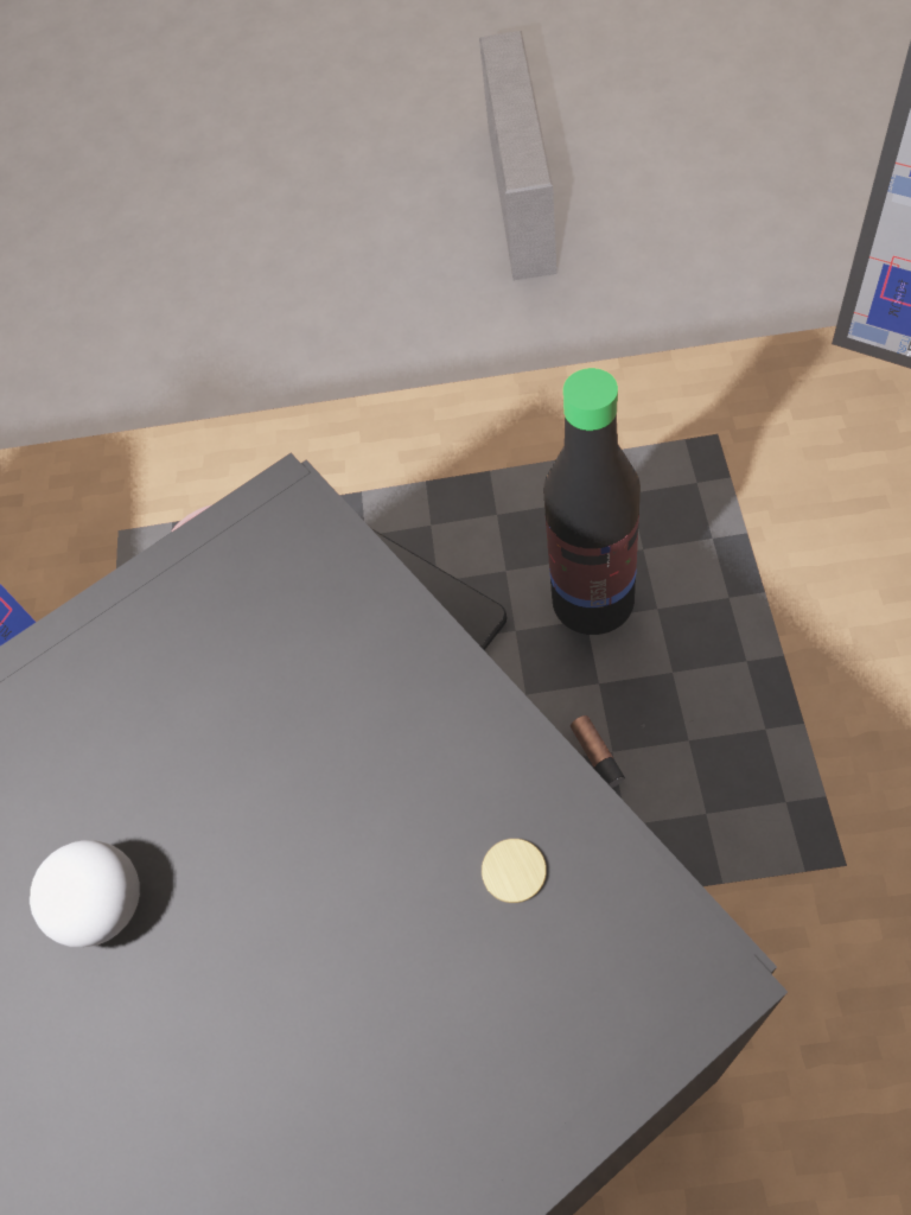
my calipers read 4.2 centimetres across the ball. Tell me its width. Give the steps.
Actual size ≈ 4.2 cm, as given
There's nothing to calculate: the width is 4.2 cm.
